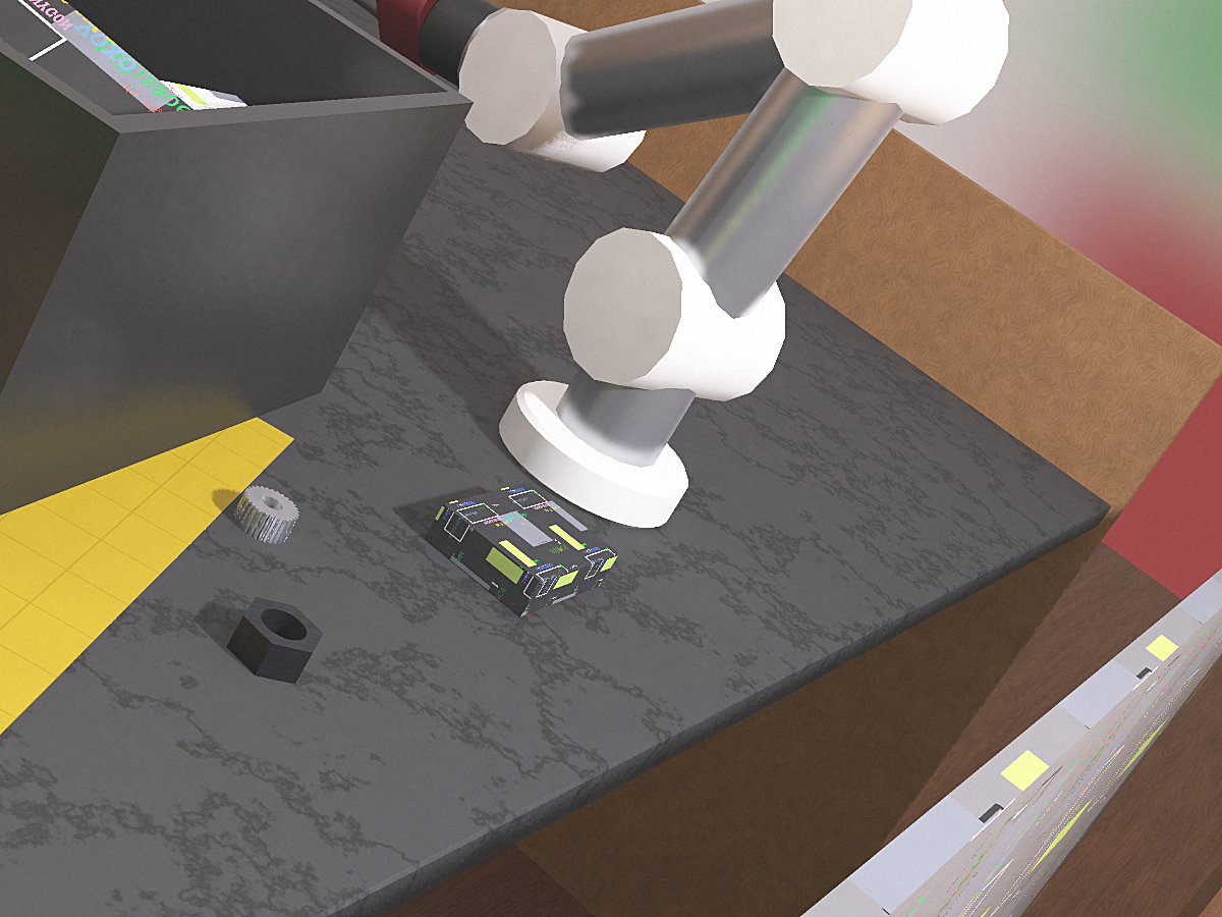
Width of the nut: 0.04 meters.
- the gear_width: 0.03 meters
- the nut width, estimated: 0.04 meters
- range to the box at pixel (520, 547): 1.22 meters
